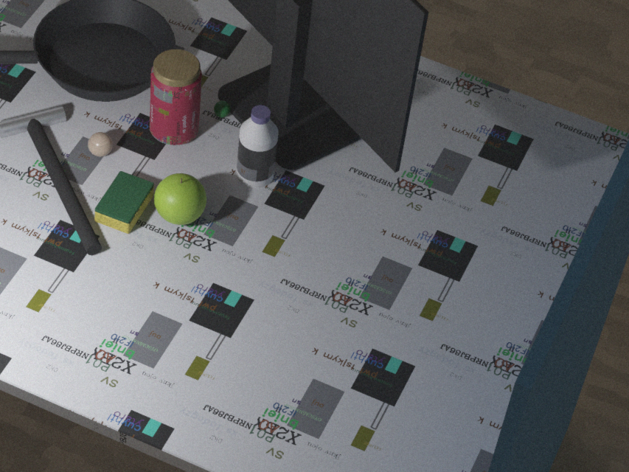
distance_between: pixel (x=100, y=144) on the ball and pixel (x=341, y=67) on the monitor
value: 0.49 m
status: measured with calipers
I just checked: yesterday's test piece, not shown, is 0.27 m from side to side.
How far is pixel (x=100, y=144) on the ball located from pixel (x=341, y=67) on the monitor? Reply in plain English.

0.49 m, as you mentioned.

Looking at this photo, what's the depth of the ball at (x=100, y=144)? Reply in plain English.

3.42 m.

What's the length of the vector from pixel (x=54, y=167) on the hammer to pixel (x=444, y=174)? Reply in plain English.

Straight line: 0.76 m.

